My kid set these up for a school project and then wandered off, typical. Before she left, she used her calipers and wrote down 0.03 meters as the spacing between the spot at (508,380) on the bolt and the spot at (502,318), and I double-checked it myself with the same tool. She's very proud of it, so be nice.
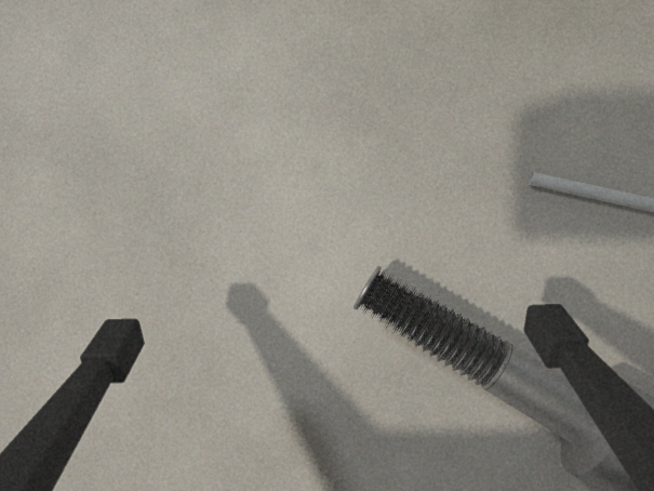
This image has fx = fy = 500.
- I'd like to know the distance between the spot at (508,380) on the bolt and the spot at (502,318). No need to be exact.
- 0.03 meters
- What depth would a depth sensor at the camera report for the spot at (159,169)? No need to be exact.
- 0.19 meters
